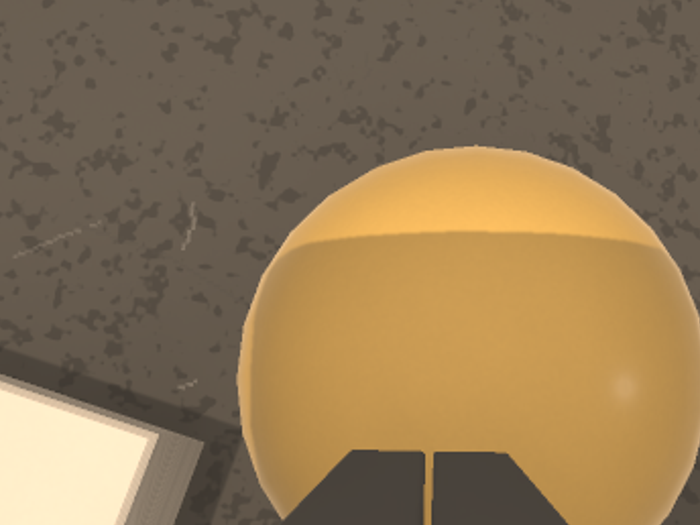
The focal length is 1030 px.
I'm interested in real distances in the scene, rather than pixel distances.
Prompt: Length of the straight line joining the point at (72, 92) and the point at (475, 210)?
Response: 95 millimeters

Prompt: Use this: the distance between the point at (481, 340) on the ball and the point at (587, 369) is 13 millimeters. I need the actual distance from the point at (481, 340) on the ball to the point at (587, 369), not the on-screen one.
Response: 13 millimeters

